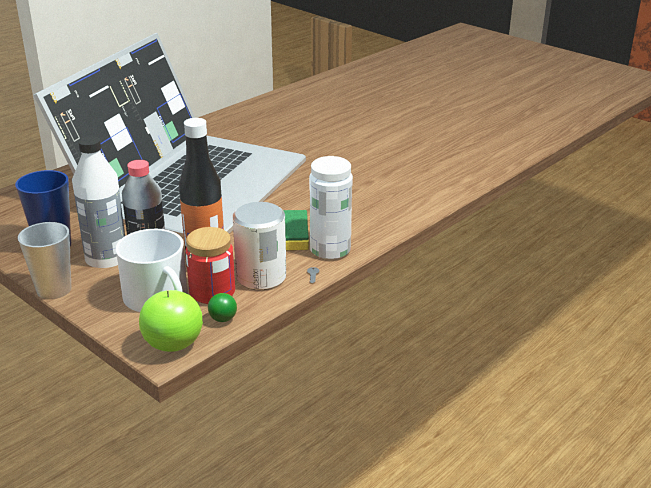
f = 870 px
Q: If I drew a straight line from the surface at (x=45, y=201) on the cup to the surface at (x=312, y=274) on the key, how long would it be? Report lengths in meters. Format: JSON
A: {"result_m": 0.41}
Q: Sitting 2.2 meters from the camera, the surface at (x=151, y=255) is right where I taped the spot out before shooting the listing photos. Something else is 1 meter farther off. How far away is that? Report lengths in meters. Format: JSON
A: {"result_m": 3.2}
